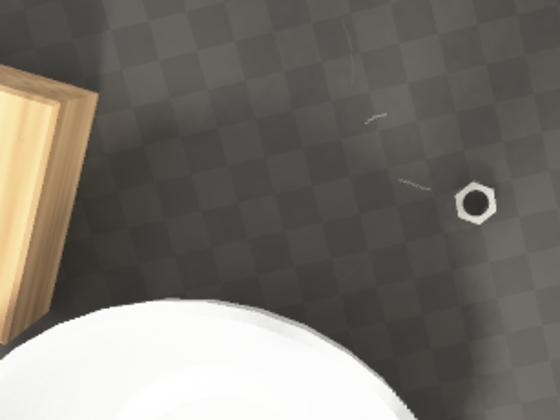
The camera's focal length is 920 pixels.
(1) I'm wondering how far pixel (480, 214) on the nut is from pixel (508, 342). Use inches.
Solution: around 1.4 inches
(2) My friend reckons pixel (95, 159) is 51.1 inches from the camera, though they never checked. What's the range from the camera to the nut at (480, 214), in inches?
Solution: around 8.9 inches
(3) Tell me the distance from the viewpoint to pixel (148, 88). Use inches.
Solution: around 9.3 inches
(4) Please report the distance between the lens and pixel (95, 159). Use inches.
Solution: around 9.6 inches
